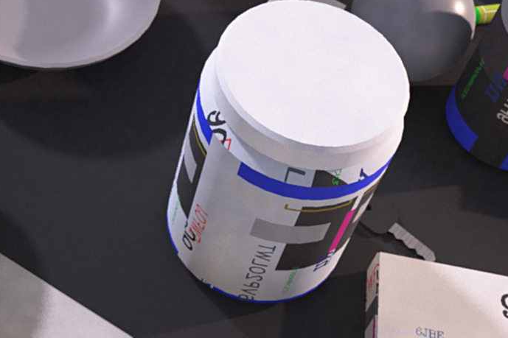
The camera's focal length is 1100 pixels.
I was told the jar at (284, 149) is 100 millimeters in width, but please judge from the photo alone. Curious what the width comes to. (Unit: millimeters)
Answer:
about 83 millimeters
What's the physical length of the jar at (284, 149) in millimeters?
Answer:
about 140 millimeters
